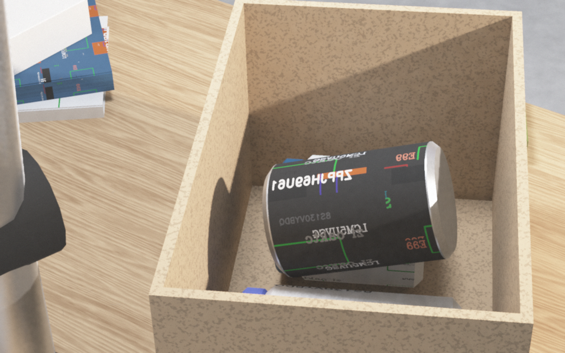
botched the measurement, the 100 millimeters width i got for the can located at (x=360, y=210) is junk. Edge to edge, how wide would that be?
73 millimeters
